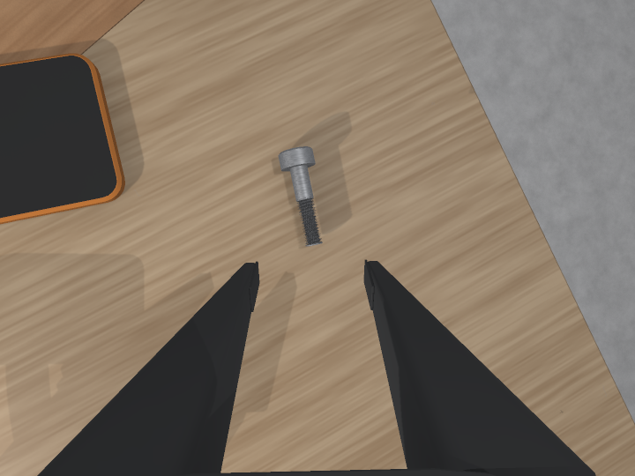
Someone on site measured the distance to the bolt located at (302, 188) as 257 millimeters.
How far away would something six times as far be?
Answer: 1542 millimeters
